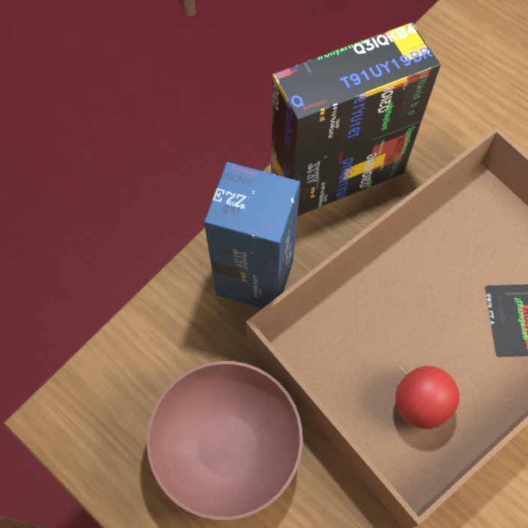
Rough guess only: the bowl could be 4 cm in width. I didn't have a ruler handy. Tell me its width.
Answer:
Close to 16 cm.
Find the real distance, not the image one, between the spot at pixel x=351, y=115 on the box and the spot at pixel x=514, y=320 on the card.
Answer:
Roughly 31 cm in a straight line.
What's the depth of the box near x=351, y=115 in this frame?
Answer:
77 cm or so.
